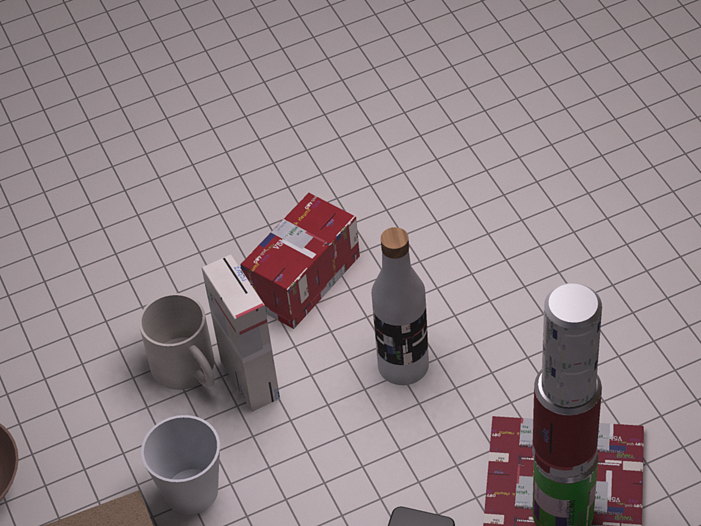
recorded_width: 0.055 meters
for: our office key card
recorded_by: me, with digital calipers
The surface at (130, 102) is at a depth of 2.37 meters.
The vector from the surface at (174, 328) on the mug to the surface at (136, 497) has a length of 0.26 meters.
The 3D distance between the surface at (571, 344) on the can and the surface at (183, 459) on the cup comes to 0.54 meters.
